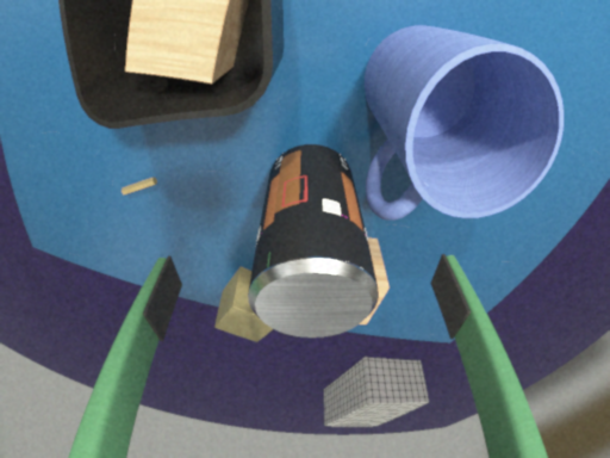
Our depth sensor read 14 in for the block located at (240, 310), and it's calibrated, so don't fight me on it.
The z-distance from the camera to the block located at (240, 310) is 14 in.
